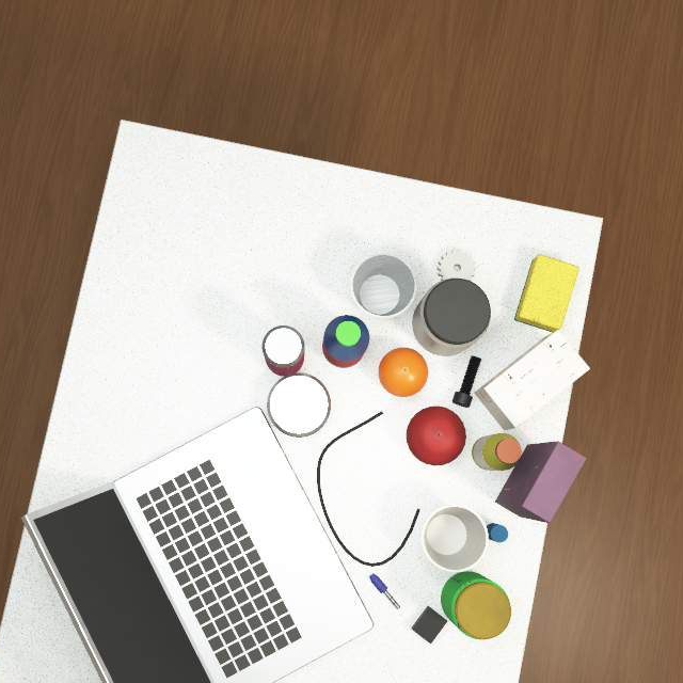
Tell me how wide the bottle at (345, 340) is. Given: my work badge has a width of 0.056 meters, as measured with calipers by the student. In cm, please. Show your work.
Distance ≈ 137.3 cm
Opposite edges: (322, 341), (368, 341)
Size in pixels = 368 - 322 = 46 px
Focal length ≈ 1100 px
True size = distance * size in pixels / focal length = 137.3 * 46 / 1100 = 5.7 cm
